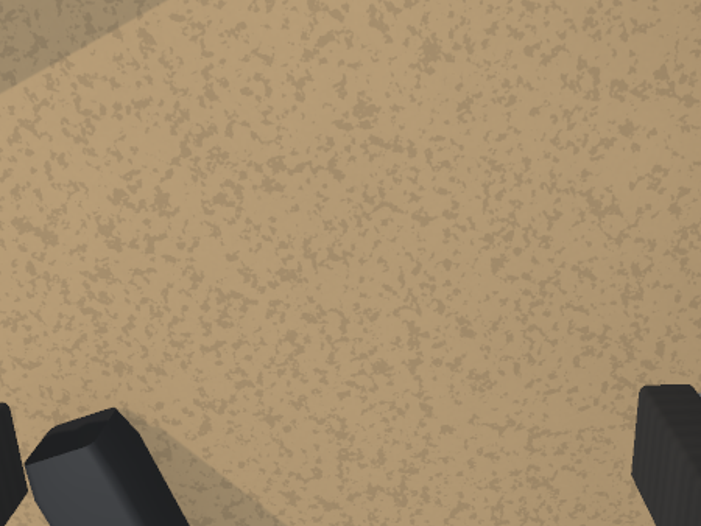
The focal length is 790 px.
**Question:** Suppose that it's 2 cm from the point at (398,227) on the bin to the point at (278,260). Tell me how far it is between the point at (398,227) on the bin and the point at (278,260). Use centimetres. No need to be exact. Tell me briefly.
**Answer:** Straight line: 2 cm.

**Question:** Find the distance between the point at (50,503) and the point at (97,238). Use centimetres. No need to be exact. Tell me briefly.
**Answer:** Straight line: 4 cm.

